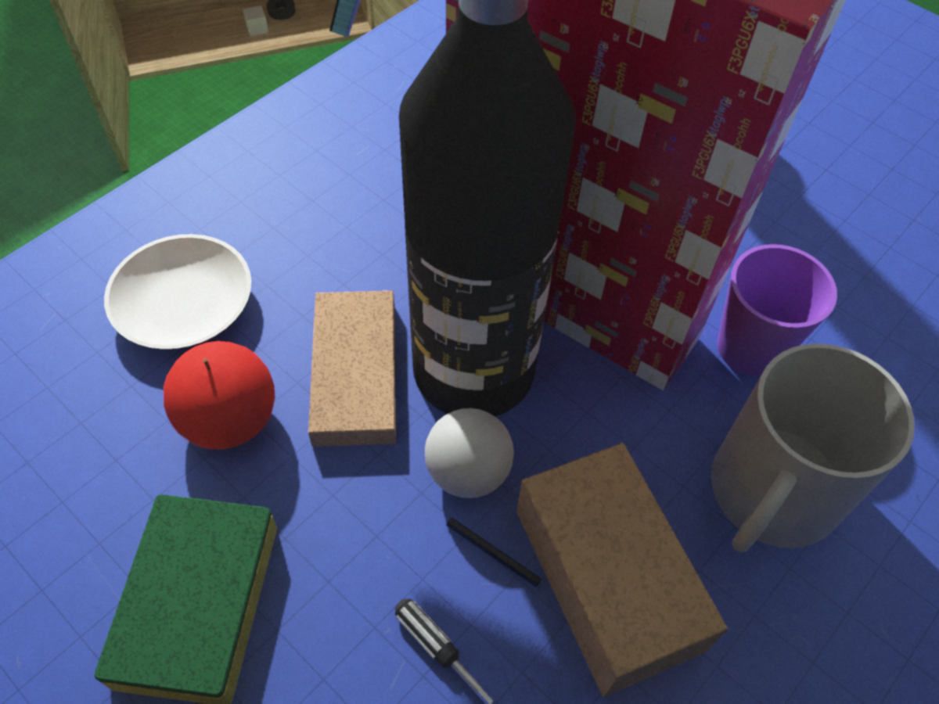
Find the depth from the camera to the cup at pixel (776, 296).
24.7 inches
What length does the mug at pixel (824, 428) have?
5.2 inches
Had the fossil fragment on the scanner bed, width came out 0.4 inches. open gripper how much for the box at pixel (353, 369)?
2.2 inches
